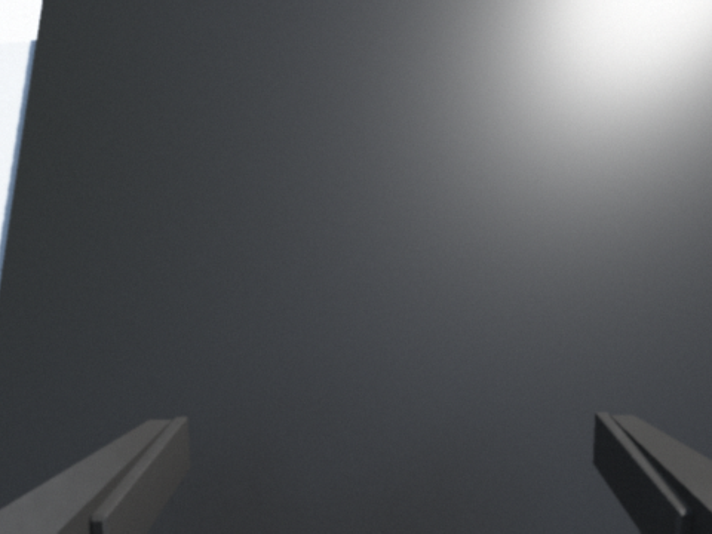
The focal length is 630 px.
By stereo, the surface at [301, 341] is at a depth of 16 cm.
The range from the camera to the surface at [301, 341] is 16 cm.
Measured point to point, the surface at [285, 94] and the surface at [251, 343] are 7 cm apart.
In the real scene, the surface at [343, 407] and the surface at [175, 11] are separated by 13 cm, point to point.
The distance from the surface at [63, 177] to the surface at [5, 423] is 6 cm.
